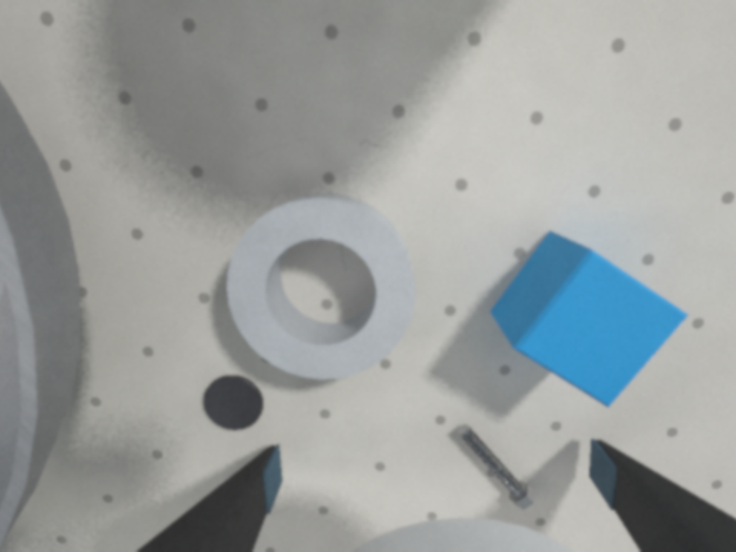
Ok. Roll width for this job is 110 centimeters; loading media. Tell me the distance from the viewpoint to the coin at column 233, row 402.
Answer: Around 15.9 centimeters.
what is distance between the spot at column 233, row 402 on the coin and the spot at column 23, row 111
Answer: Around 11.2 centimeters.
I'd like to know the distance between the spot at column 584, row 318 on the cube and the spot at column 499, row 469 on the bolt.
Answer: Around 7.2 centimeters.
